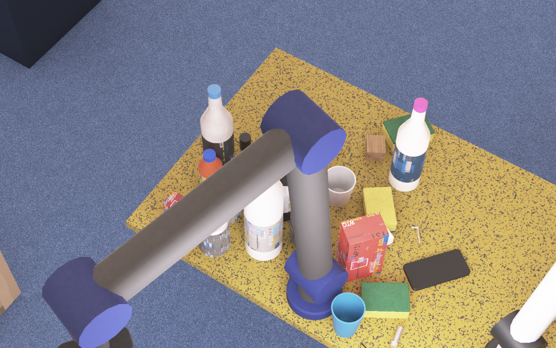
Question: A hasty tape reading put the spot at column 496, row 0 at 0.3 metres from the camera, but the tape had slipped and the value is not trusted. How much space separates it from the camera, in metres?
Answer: 3.58

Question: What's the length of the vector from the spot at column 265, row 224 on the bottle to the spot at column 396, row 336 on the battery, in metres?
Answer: 0.38

